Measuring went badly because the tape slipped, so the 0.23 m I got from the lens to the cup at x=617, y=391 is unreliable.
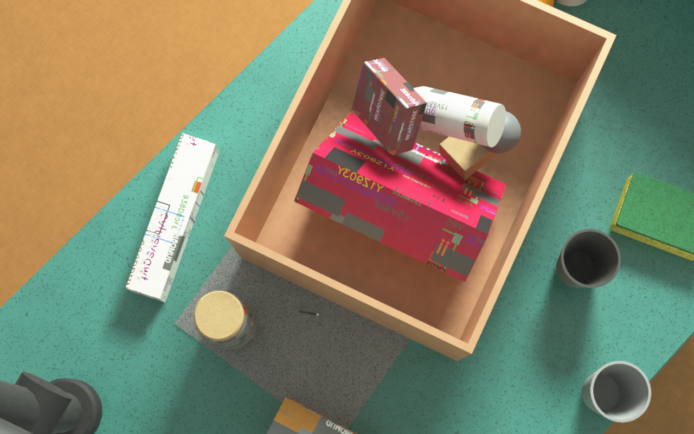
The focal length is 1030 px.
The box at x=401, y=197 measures 0.214 m across.
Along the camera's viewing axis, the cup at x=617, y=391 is 1.273 m out.
